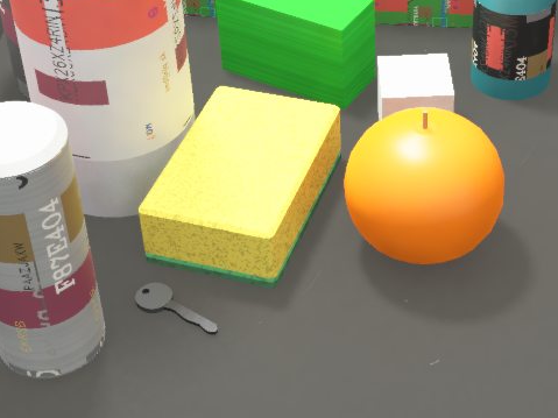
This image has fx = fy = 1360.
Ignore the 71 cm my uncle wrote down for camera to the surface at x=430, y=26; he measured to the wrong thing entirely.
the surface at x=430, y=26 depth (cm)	88
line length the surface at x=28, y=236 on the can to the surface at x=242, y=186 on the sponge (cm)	14
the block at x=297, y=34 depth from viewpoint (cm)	80
